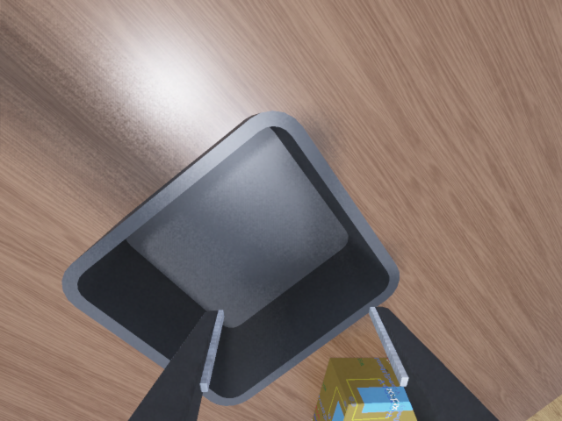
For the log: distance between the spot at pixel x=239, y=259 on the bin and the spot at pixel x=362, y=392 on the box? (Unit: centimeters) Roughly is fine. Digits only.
19
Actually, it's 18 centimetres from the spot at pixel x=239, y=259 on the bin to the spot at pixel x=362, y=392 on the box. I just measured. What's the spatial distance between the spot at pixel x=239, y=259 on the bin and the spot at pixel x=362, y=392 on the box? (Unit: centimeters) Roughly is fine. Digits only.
18
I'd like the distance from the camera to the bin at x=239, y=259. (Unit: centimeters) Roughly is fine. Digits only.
24
